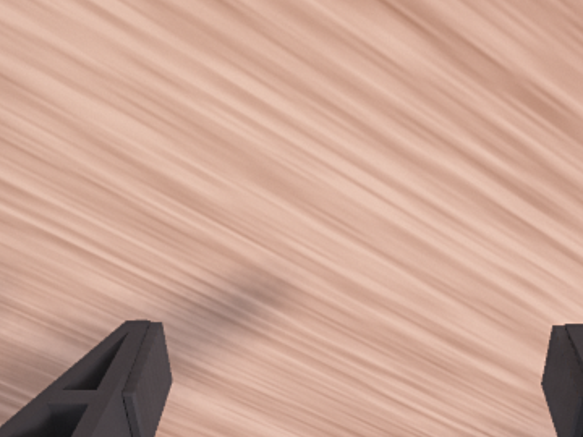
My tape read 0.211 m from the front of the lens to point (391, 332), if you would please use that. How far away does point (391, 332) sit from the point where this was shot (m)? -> 0.211 m.
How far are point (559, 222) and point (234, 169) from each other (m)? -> 0.089 m.
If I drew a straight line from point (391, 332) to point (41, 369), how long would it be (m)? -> 0.116 m.
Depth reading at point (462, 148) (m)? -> 0.169 m.
